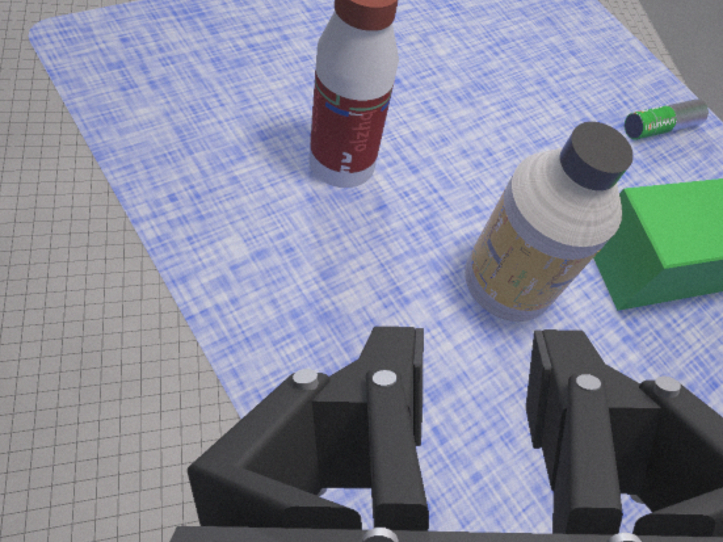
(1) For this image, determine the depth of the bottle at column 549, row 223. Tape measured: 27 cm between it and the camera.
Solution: 27 cm
